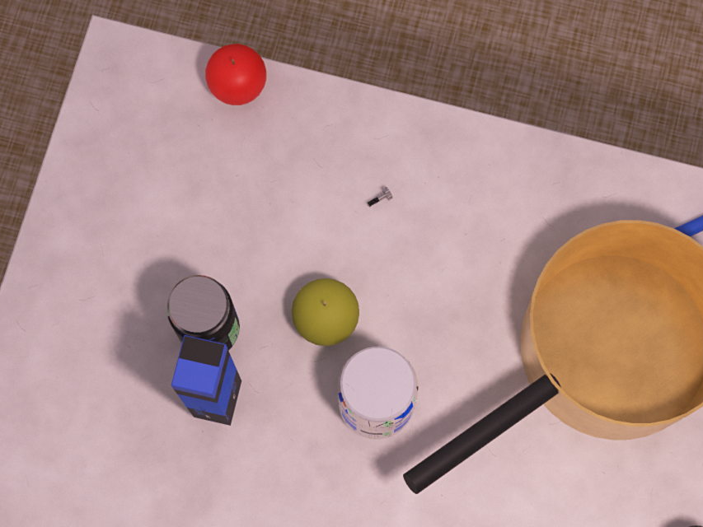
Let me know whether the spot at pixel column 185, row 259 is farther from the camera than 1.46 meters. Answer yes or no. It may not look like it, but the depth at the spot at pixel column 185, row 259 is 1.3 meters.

no

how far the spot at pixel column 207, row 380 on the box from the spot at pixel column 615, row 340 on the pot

I get 0.37 meters.

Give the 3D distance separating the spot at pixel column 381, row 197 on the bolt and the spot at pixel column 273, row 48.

0.82 meters

